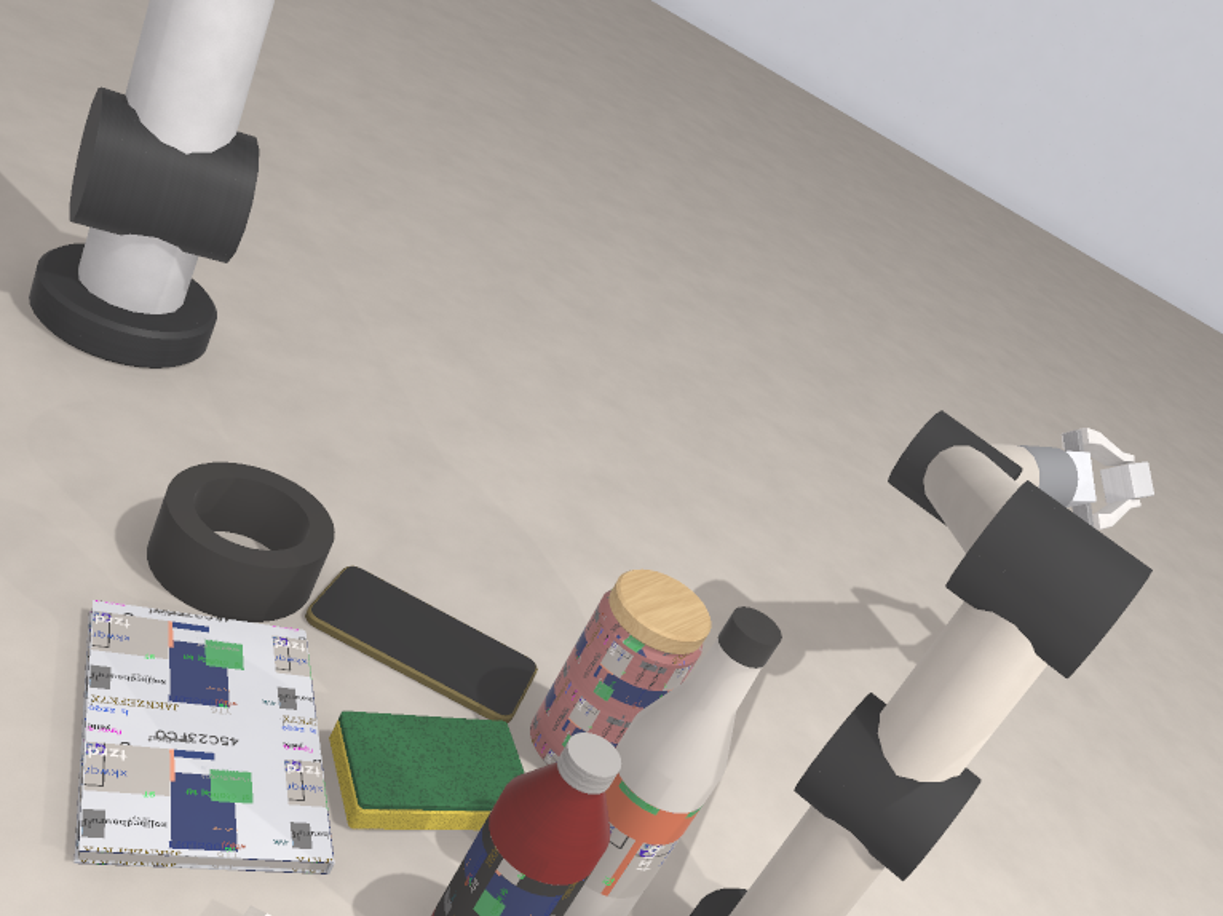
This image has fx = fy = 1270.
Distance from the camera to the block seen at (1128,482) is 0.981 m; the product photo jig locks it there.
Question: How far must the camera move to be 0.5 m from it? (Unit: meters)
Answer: 0.481 m

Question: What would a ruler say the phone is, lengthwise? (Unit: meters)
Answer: 0.136 m

